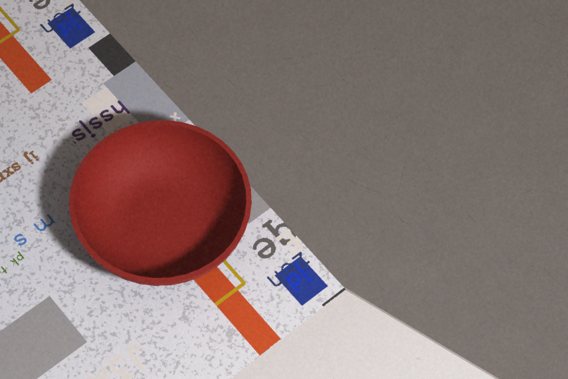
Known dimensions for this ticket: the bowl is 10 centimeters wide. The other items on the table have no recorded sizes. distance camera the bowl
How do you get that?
Actual size = 10.0 cm (as stated)
Endpoints: (69, 203), (251, 203)
Size in pixels = 251 - 69 = 182 px
Focal length: about 1320 px
Depth = focal length * actual size / size in pixels = 1320 * 10.0 / 182 = 72.5 cm
